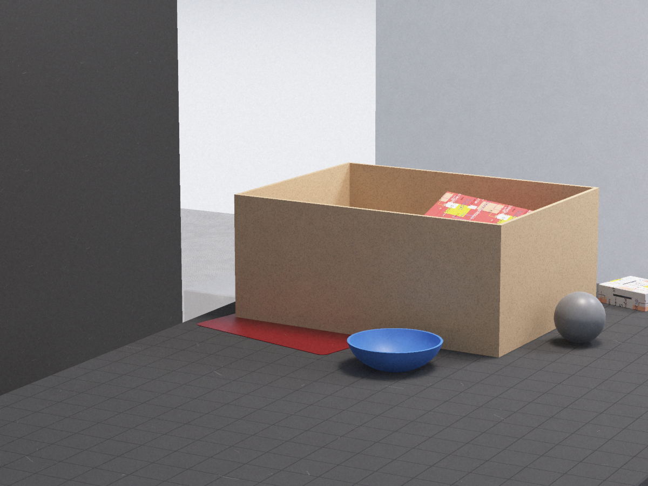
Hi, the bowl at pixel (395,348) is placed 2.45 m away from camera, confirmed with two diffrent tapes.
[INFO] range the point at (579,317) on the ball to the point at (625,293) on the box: 0.24 m
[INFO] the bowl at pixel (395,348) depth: 2.45 m
